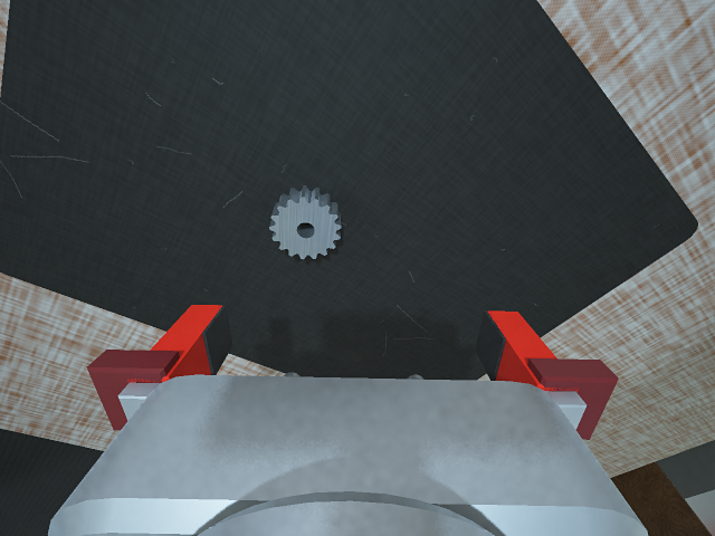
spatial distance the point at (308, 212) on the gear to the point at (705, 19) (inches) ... 9.8
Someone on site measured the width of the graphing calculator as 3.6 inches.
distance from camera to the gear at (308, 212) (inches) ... 8.1
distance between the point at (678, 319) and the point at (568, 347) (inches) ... 4.4
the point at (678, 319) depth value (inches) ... 12.9
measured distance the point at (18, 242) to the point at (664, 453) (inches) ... 35.2
